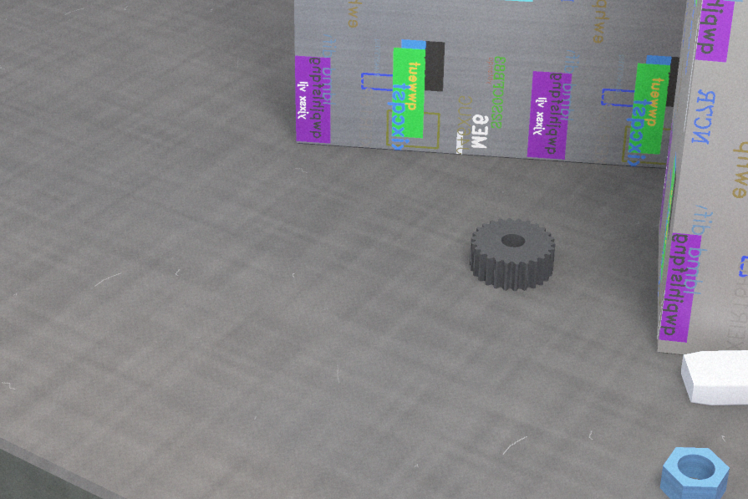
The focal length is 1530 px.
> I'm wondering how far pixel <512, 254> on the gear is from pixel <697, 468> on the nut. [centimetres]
10.7
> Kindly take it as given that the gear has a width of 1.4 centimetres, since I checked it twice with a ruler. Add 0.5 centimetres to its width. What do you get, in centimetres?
1.9
